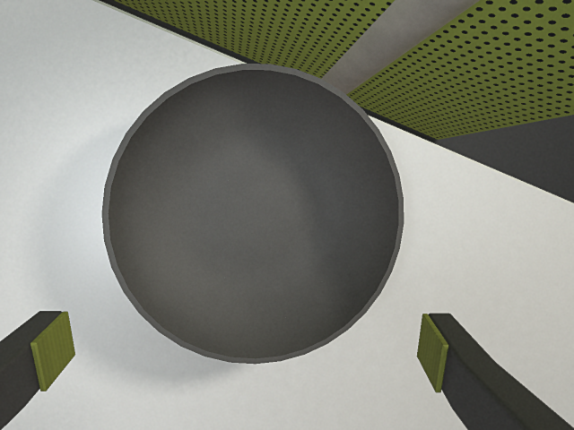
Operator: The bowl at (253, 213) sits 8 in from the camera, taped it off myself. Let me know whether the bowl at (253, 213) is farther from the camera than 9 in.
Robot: no
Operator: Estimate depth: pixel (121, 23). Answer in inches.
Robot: Depth: 7 in.
